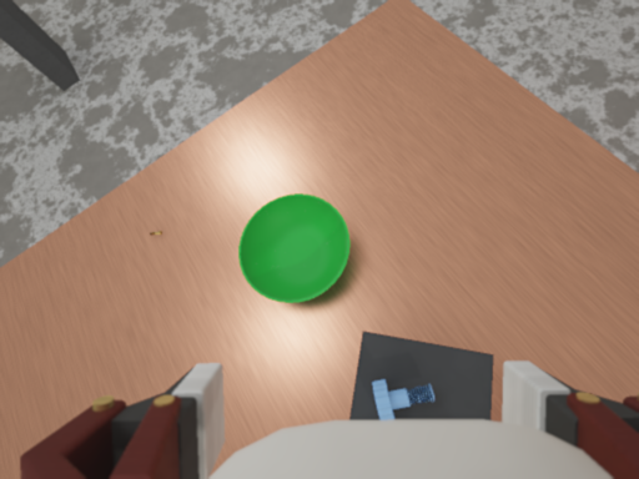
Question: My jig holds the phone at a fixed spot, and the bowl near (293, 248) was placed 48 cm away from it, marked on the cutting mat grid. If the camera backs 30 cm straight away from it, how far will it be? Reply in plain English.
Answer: That comes to 78 cm.

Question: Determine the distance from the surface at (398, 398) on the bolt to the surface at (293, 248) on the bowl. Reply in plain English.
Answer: It comes to 22.9 cm.

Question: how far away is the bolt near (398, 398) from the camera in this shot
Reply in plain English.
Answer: That's 33 cm.

